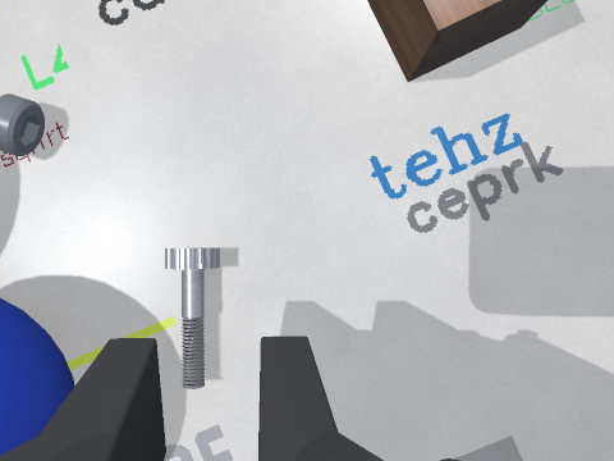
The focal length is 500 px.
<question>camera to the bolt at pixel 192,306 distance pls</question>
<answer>~12.8 centimetres</answer>
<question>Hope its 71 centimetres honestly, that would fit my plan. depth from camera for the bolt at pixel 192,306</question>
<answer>~12.8 centimetres</answer>
